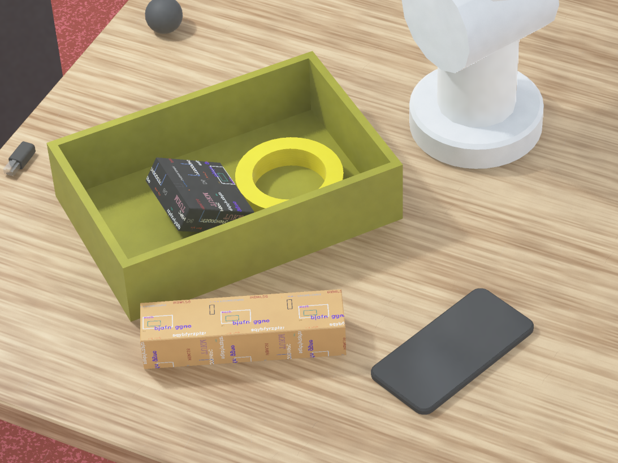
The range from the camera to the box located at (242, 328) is 186 cm.
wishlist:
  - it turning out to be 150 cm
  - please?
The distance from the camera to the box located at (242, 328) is 186 cm.
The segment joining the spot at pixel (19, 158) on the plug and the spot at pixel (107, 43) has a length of 22 cm.
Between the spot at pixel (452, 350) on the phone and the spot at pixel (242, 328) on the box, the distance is 20 cm.
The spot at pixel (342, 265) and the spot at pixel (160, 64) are 37 cm apart.
